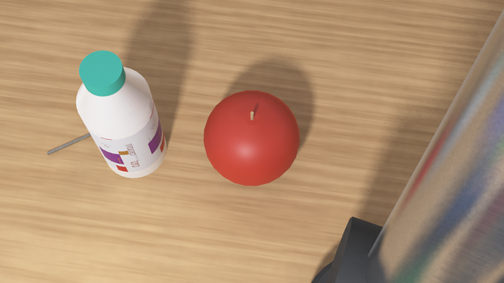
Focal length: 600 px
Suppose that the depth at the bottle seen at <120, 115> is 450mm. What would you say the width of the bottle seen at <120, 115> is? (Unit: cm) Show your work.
Depth ~ 45.0 cm (your figure)
Edges: (88, 130), (151, 96)
Apparent size = sqrt((151 - 88)**2 + (130 - 96)**2) = 72 px
Physical size = depth * apparent size / focal length = 45.0 * 72 / 600 = 5.4 cm
